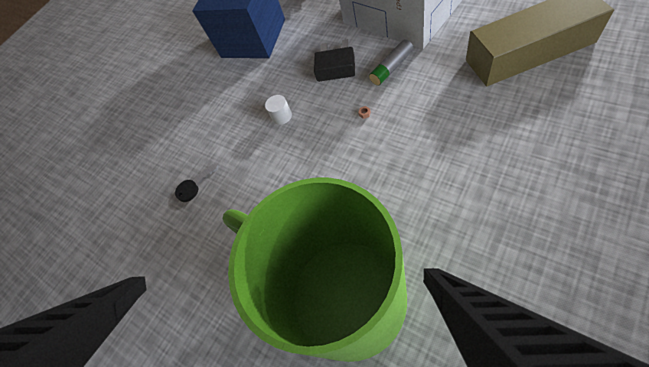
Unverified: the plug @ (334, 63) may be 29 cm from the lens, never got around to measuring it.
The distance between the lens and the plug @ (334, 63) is 34.2 cm.
